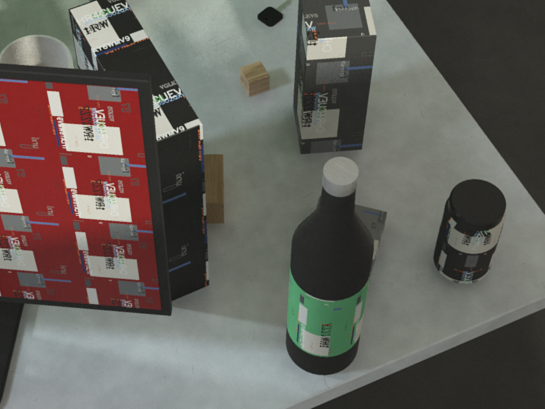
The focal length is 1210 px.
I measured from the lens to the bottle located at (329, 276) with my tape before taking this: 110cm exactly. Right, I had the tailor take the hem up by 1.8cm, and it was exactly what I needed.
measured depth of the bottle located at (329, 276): 110cm.
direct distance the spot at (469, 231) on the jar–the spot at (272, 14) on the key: 45.2cm.
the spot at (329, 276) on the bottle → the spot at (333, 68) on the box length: 29.1cm.
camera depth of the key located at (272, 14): 155.1cm.
